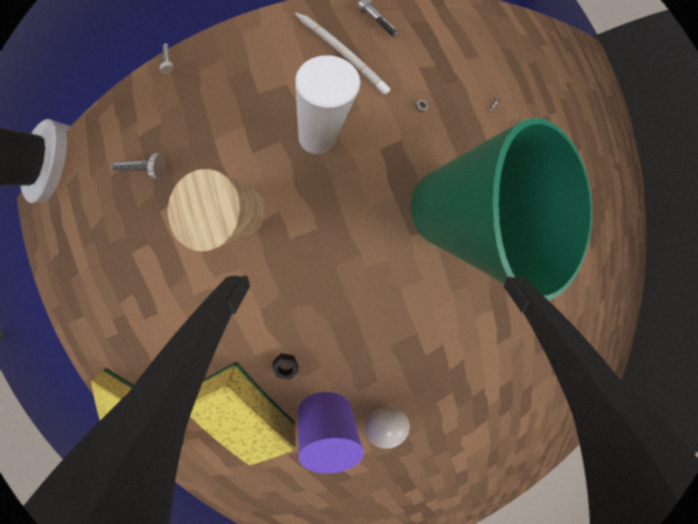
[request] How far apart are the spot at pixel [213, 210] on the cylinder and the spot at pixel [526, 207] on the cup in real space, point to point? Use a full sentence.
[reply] The distance from the spot at pixel [213, 210] on the cylinder to the spot at pixel [526, 207] on the cup is 18.8 centimeters.
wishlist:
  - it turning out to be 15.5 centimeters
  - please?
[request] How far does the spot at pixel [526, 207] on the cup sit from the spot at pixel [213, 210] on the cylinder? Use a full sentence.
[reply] The straight-line distance between the spot at pixel [213, 210] on the cylinder and the spot at pixel [526, 207] on the cup is 18.8 centimeters.
